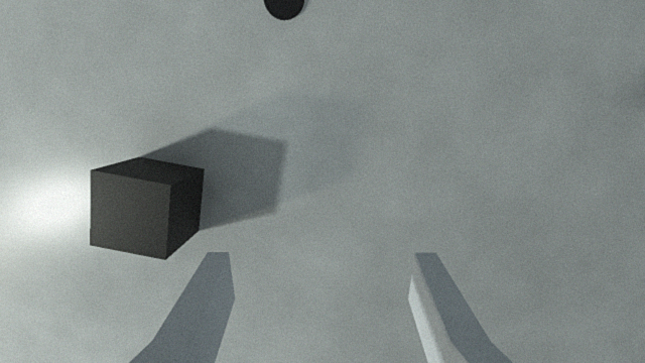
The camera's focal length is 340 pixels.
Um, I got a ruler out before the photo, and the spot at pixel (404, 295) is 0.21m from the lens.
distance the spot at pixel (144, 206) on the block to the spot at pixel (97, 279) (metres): 0.099
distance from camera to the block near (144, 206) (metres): 0.165
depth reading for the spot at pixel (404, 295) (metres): 0.21
